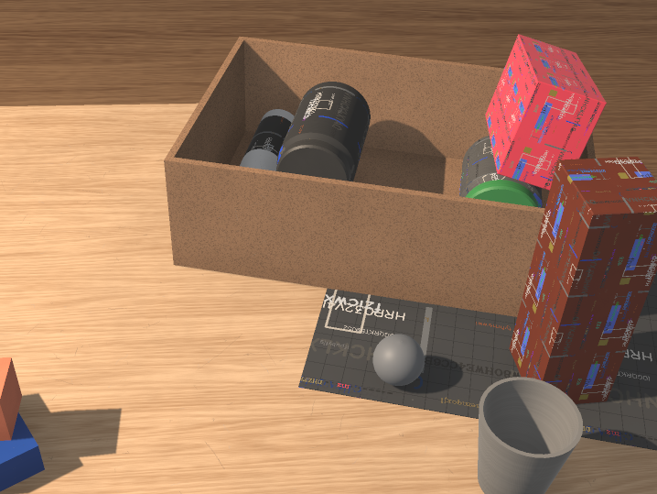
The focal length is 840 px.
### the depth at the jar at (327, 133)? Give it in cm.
The depth is 81.1 cm.

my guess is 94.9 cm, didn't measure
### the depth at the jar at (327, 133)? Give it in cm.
That's 81.1 cm.

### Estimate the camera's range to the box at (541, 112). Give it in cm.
72.6 cm, roughly.

